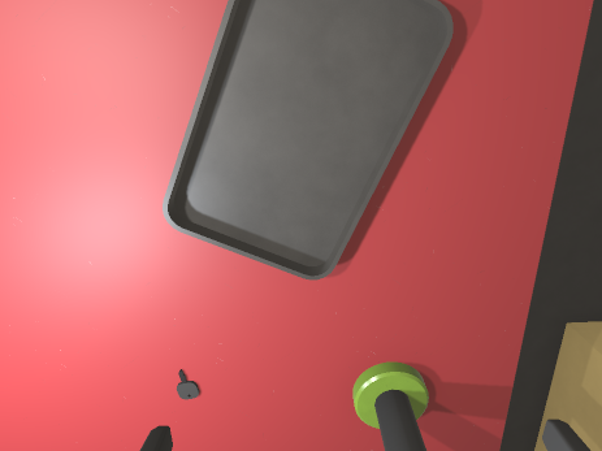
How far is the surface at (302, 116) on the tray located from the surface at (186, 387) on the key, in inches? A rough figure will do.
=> 14 inches
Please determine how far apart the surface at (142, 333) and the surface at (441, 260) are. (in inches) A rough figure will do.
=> 14 inches
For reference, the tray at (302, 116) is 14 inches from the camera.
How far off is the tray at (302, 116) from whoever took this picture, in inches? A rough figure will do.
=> 14 inches
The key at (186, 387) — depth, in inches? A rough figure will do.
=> 18 inches
